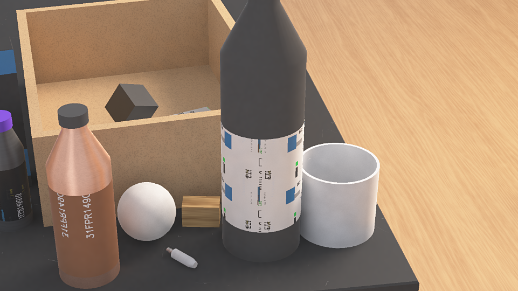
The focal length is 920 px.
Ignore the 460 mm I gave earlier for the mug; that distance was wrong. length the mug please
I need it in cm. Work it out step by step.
Distance: about 104.3 cm
Endpoints: (337, 247), (342, 143)
Apparent size = sqrt((342 - 337)^2 + (247 - 143)^2) = 104 px
Real size = distance * apparent size / focal length = 104.3 * 104 / 920 = 11.8 cm
